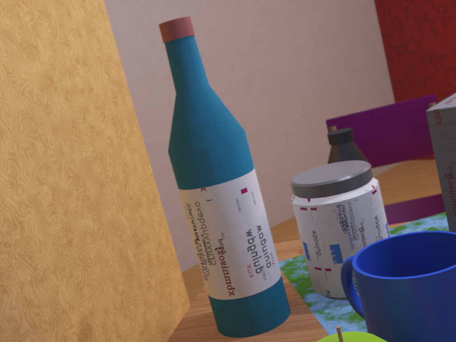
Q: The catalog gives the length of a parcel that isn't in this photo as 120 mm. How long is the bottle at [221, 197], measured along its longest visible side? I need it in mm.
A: 301
